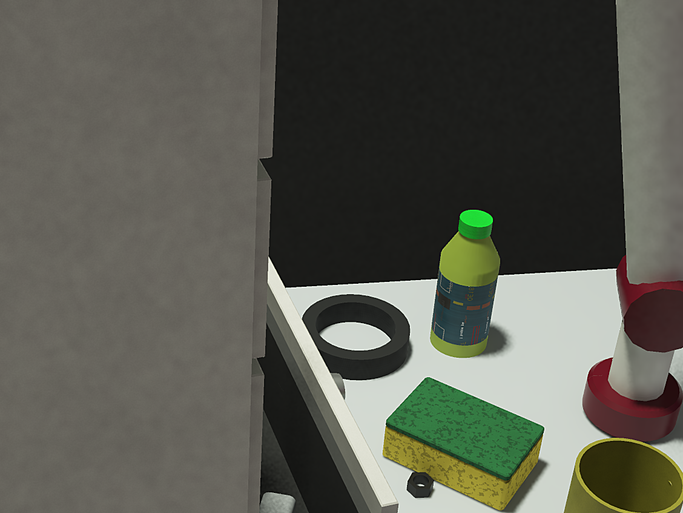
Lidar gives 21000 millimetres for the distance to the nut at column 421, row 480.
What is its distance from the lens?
About 962 millimetres, going by the photo. Is 21000 millimetres a typo?
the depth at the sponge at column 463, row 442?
about 952 millimetres
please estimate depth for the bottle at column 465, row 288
about 1066 millimetres
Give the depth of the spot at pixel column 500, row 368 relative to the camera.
about 1101 millimetres
